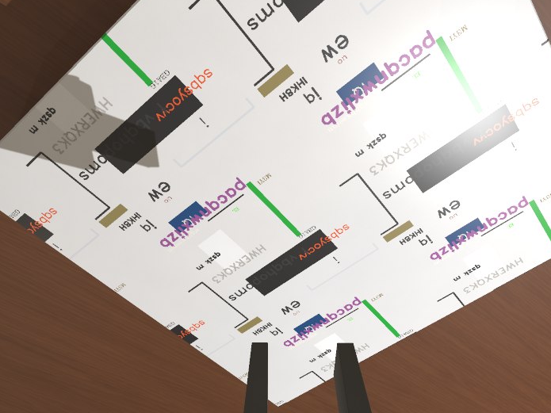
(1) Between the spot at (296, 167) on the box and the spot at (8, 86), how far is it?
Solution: 16.8 centimeters.
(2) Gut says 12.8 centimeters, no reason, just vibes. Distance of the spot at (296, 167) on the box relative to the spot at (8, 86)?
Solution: 16.8 centimeters.
